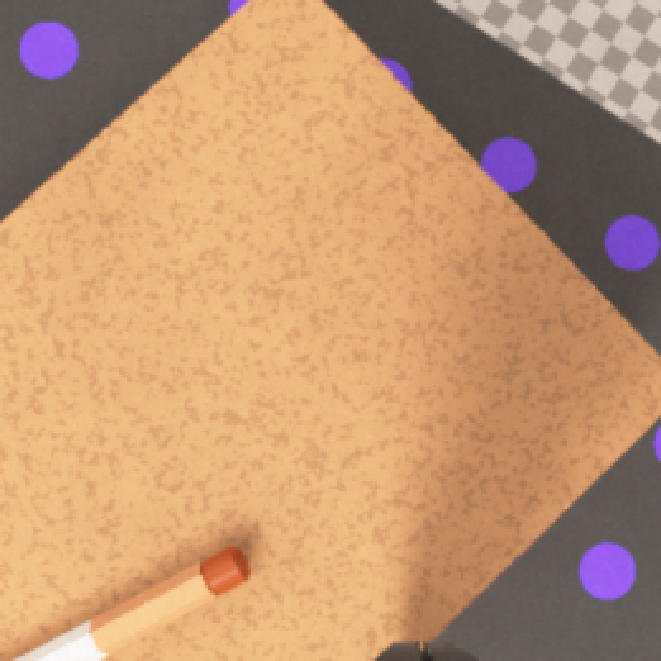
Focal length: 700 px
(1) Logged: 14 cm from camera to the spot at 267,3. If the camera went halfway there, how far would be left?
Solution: 7 cm
